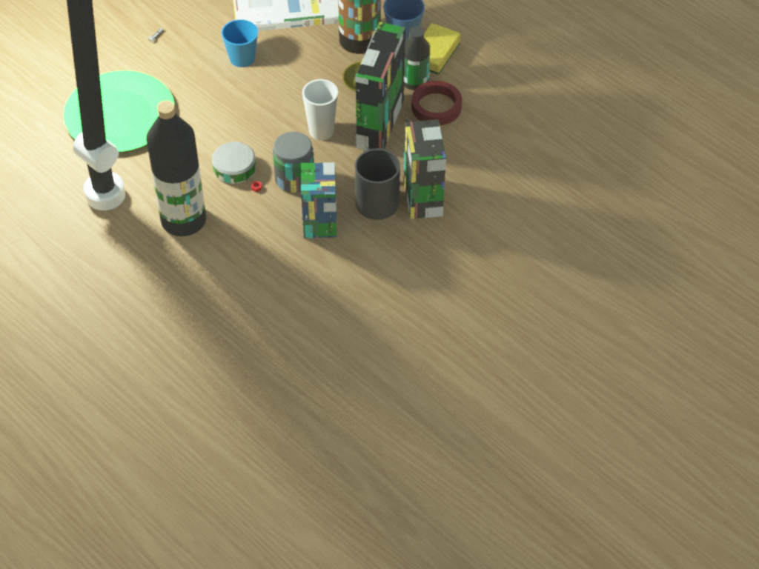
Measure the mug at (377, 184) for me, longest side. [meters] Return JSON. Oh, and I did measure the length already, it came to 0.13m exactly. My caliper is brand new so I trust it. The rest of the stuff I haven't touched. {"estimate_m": 0.13}
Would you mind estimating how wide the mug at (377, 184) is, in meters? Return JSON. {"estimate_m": 0.08}
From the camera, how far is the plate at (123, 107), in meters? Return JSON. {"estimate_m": 2.98}
